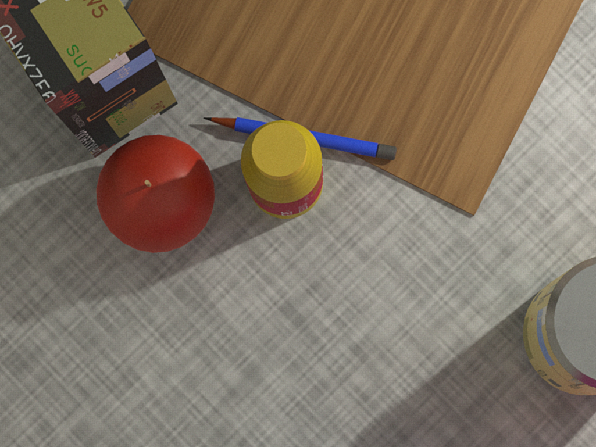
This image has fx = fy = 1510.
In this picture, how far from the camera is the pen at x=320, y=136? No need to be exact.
93 centimetres
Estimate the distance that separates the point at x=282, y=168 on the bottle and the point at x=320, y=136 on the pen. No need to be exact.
11 centimetres
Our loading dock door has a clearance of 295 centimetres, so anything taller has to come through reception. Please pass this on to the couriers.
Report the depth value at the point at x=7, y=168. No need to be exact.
94 centimetres
